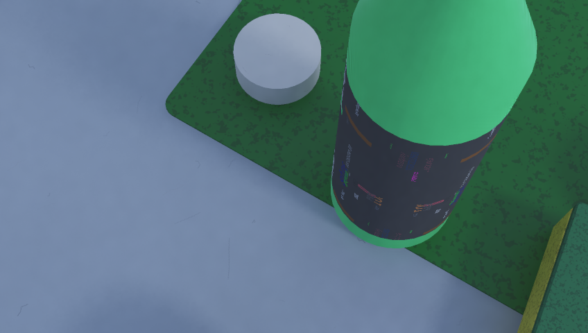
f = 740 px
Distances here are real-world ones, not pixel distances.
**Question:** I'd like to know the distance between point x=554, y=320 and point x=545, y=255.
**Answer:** Roughly 5.3 centimetres in a straight line.

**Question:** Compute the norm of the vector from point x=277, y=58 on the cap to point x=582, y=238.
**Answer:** It's about 19.1 centimetres.

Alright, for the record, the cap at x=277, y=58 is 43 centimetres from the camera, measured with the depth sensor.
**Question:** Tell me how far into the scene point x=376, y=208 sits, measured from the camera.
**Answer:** The camera is 35.8 centimetres from point x=376, y=208.

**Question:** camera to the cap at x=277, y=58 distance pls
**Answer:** The depth is 43 centimetres.

